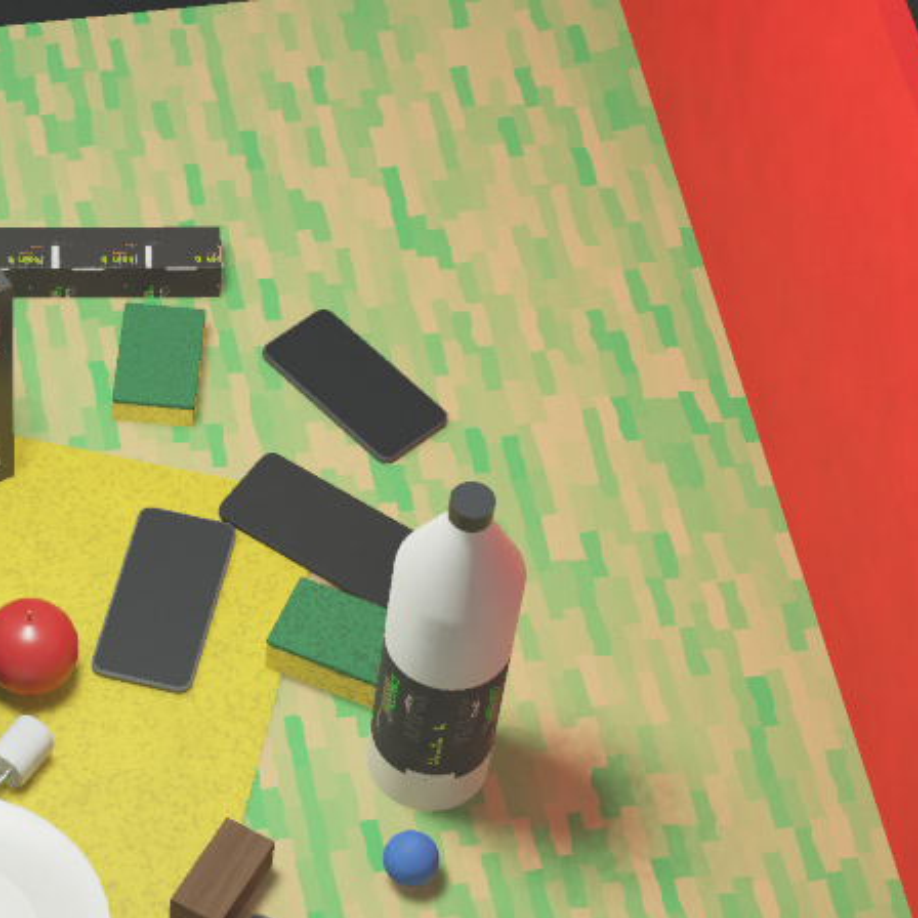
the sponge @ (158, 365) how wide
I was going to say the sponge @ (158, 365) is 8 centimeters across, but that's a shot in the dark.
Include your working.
Distance ≈ 271.1 cm
Edge pixels: (116, 359), (200, 369)
Apparent size = √((200 − 116)² + (369 − 359)²) = 85 px
Focal length ≈ 3510 px
Actual size = distance × apparent size / focal length = 271.1 × 85 / 3510 = 6.6 cm
